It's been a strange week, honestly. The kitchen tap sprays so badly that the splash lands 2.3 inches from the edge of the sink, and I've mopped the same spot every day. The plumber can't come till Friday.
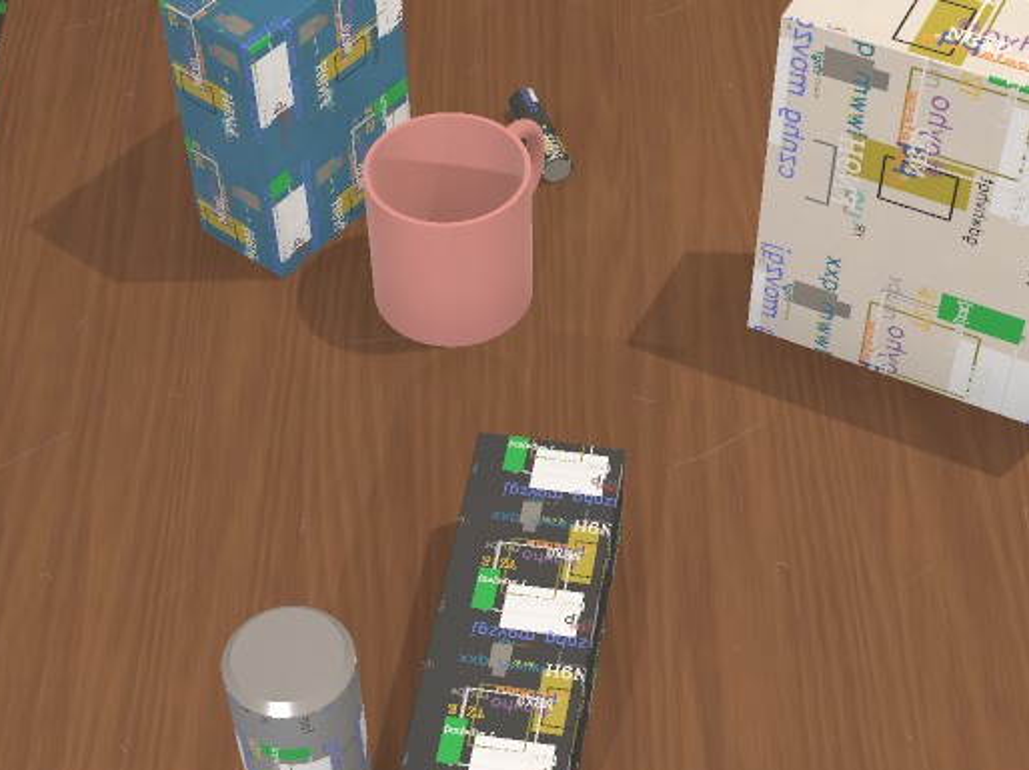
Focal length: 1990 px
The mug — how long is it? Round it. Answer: ~5 inches
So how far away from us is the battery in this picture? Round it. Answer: ~45 inches
